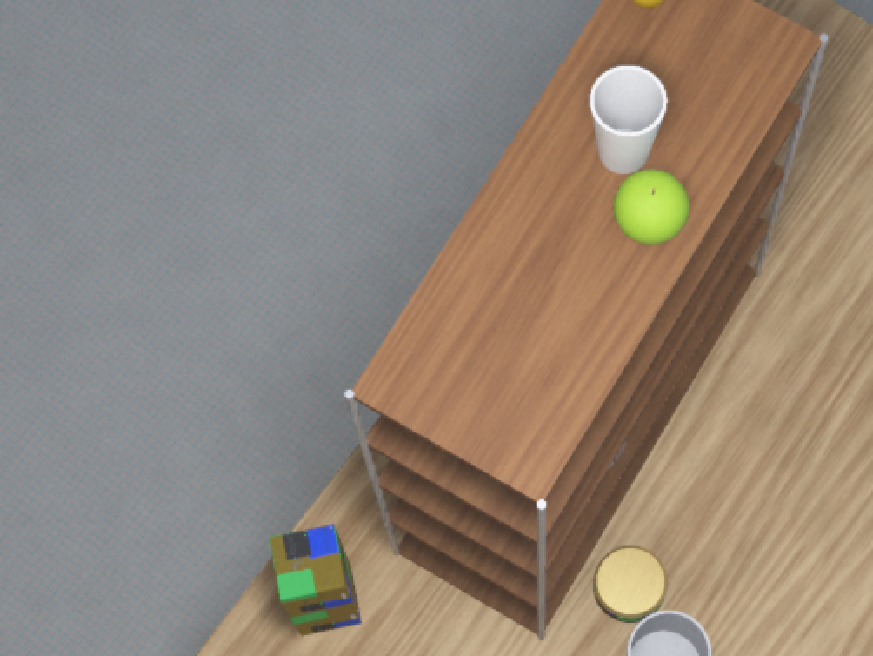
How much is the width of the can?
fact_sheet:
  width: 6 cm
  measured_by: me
6 cm
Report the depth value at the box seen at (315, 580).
162 cm
